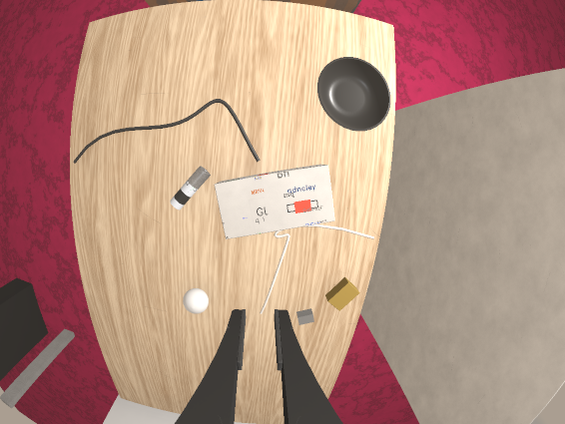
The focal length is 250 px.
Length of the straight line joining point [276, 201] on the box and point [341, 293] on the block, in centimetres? About 19.3 cm.
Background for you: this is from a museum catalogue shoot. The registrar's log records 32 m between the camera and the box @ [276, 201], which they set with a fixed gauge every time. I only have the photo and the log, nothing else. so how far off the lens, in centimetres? About 32 cm, going by the photo. Is 32 m a typo?
